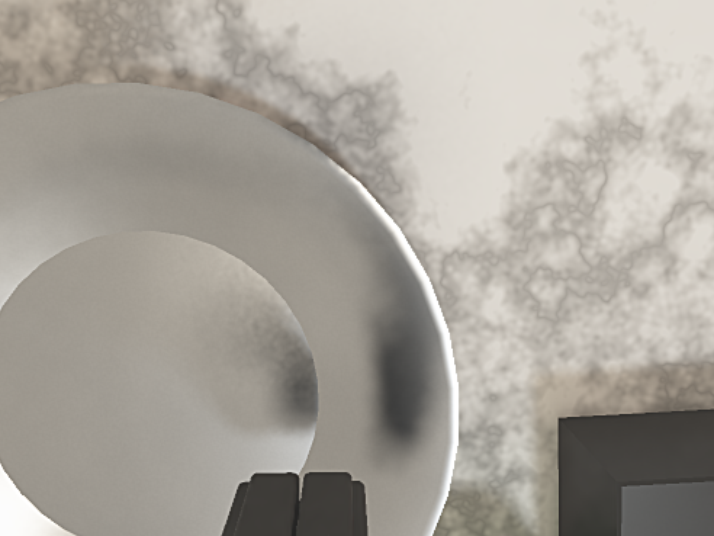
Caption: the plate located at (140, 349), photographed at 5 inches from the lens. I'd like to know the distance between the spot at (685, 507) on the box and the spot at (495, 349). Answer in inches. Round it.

2 inches

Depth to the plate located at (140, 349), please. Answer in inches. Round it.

5 inches

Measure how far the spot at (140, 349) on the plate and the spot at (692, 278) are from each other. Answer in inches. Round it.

5 inches

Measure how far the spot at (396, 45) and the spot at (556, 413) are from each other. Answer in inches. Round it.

4 inches

